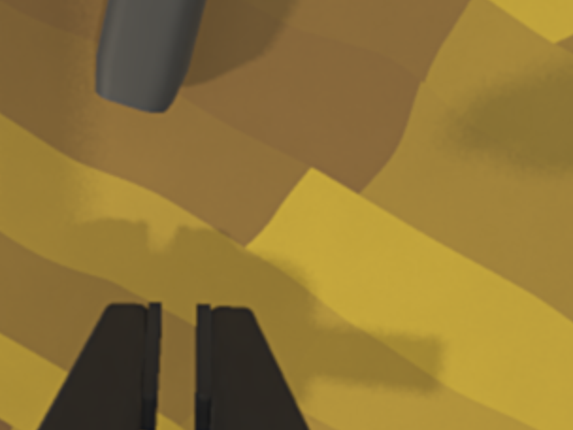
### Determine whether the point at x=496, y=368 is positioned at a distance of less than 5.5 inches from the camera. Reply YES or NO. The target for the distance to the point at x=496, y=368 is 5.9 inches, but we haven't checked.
NO

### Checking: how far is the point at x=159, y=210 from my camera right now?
6.5 inches

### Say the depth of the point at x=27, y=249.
6.8 inches

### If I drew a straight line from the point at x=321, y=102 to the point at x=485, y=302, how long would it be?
1.8 inches

